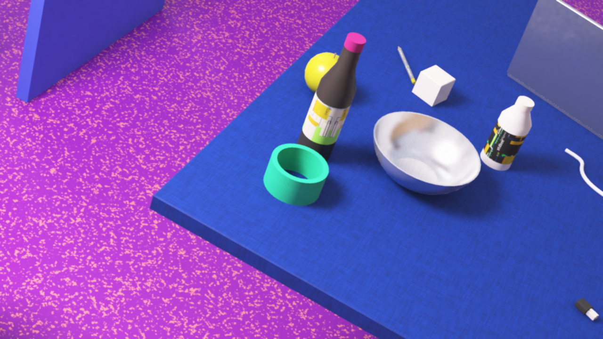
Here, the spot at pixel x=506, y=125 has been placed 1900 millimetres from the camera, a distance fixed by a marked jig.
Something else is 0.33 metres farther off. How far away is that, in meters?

2.23 metres

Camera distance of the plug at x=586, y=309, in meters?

1.7 metres

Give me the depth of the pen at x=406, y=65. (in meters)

2.13 metres

